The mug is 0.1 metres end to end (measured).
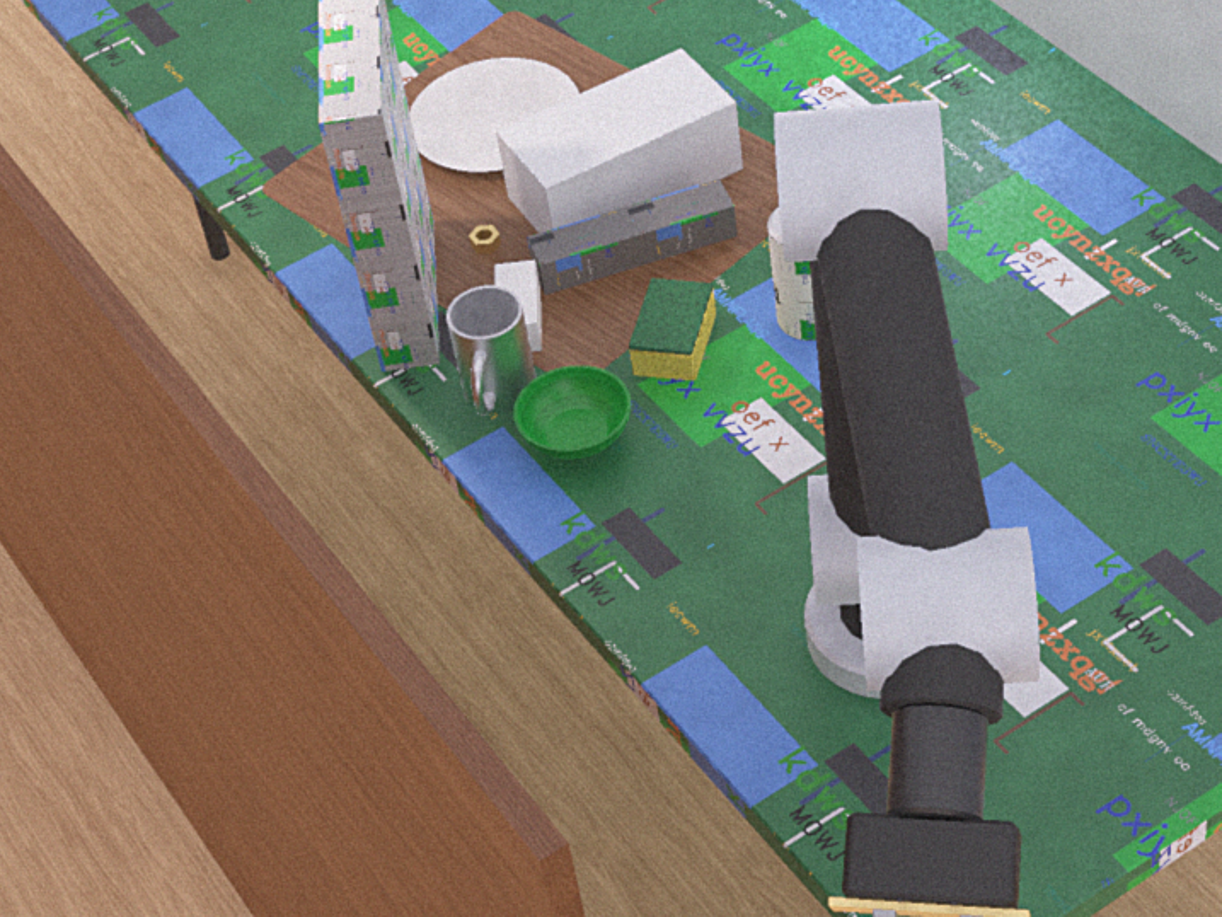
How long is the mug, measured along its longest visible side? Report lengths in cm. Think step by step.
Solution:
Physical span = 10.0 cm (from the question)
So the length is 10.0 cm.
